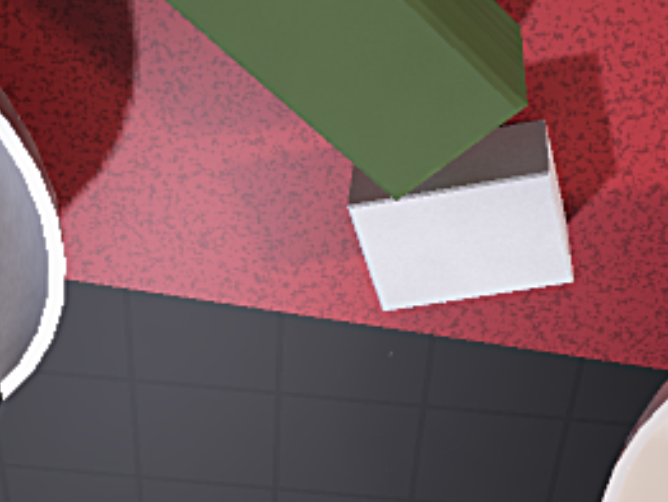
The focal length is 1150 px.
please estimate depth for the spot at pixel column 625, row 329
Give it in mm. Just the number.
275

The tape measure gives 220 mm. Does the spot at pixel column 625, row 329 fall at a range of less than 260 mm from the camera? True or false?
true

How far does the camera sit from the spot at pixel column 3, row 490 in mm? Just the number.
269

